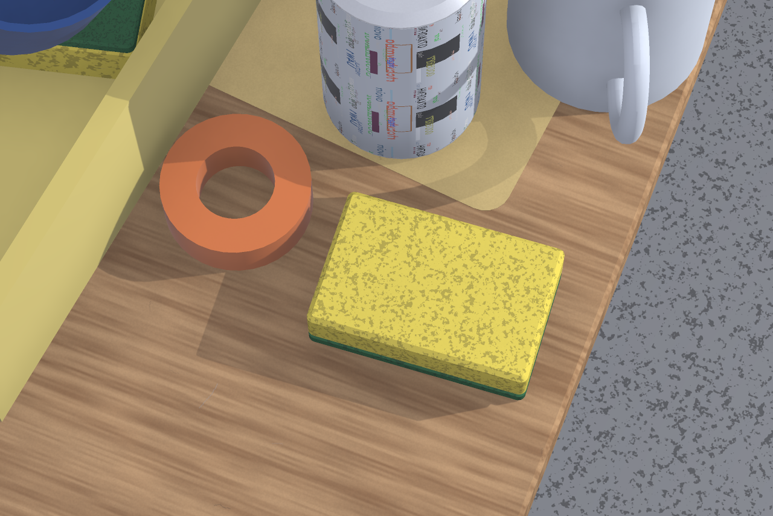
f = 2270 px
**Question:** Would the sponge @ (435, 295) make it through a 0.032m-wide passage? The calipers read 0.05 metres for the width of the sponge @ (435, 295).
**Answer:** Nope.

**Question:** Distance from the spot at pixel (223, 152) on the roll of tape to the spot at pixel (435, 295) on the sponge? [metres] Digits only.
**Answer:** 0.088

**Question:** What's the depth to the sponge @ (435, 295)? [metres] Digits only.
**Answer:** 0.72

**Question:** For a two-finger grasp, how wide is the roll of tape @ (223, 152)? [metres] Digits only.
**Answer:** 0.049

